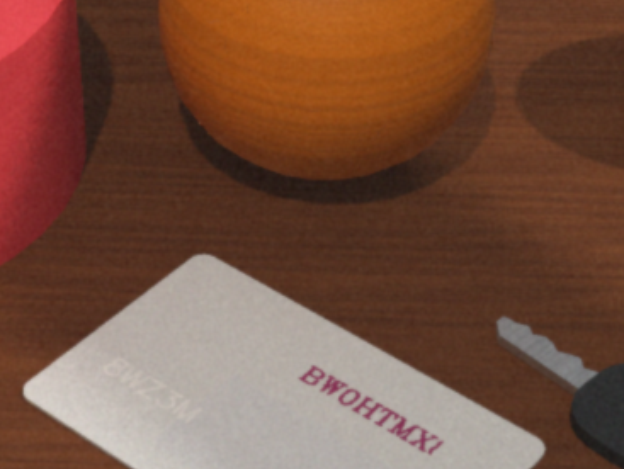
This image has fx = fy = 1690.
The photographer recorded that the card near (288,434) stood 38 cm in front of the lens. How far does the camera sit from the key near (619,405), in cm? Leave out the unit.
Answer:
38.6
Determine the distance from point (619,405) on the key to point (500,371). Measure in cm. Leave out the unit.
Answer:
3
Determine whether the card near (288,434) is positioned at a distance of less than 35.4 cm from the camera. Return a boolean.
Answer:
false
